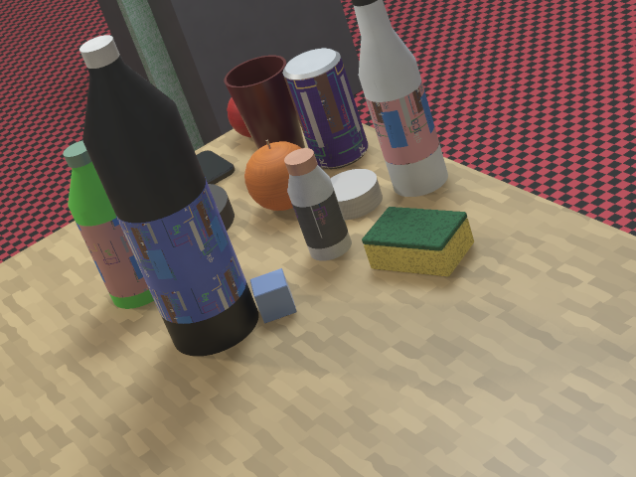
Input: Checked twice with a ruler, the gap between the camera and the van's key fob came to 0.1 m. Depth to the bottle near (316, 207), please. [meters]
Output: 1.264 m
